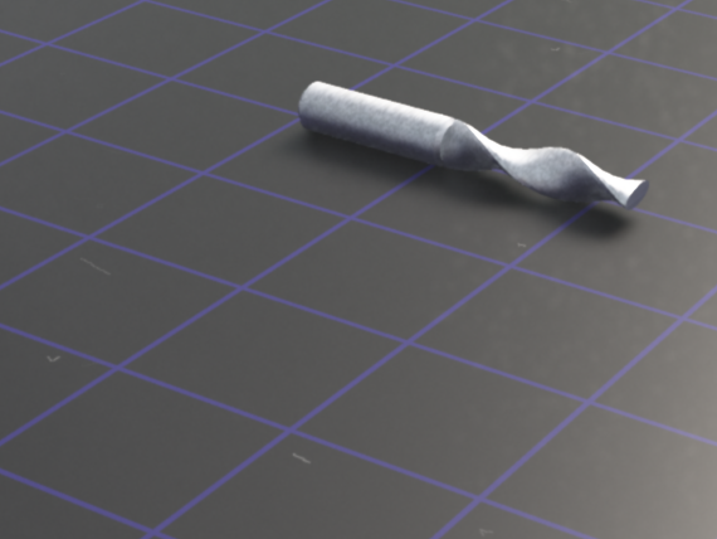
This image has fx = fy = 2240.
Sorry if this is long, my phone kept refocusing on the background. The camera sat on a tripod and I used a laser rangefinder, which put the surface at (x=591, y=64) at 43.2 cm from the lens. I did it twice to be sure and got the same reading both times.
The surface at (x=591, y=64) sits 43.2 cm from the camera.
